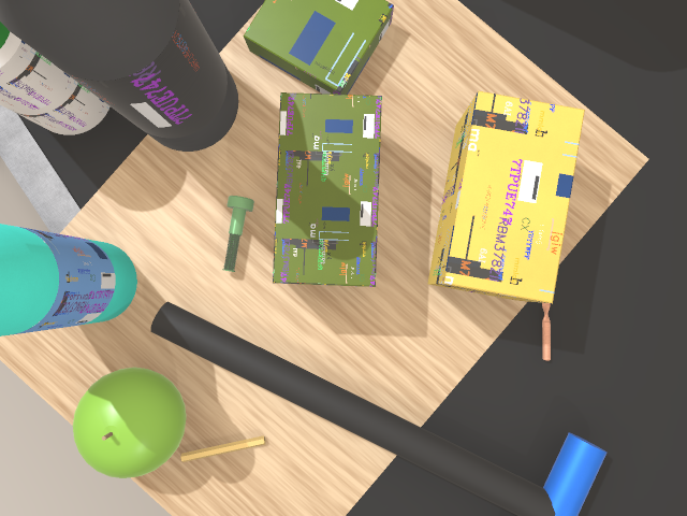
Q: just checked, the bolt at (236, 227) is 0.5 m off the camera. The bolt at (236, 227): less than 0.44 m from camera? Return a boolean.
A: false
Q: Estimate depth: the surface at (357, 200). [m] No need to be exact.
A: 0.42 m
